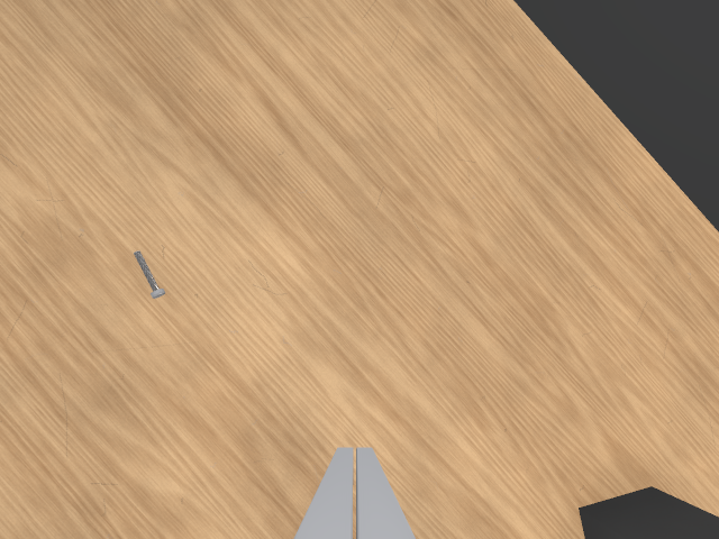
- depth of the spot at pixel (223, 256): 181 millimeters
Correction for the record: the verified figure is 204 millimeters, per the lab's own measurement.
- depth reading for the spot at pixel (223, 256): 204 millimeters
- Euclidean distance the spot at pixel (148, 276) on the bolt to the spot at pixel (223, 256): 37 millimeters
